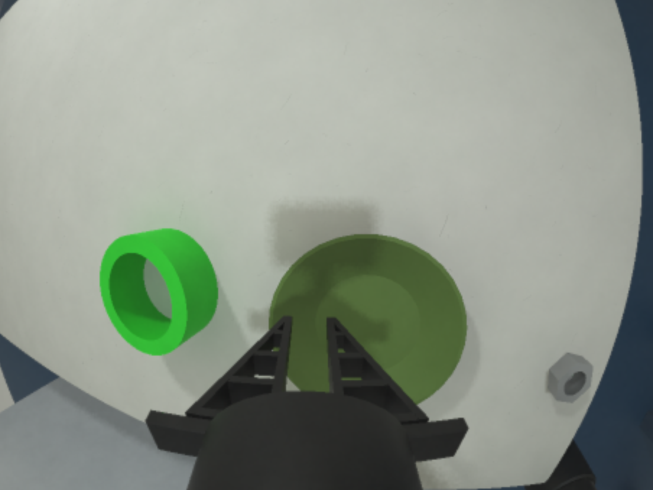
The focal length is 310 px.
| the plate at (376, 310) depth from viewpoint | 0.23 m |
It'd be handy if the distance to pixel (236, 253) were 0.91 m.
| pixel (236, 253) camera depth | 0.25 m |
